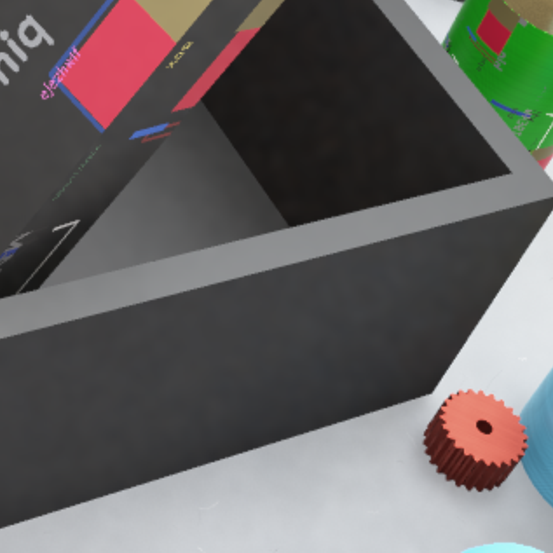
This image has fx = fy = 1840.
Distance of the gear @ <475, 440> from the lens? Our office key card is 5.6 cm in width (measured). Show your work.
True span ≈ 3.4 cm
Edge pixels: (437, 413), (513, 468)
Span in pixels = √((513 − 437)² + (468 − 413)²) = 94 px
Distance from the camera = focal length × true span ÷ span in pixels = 1840 × 3.4 ÷ 94 = 66.6 cm
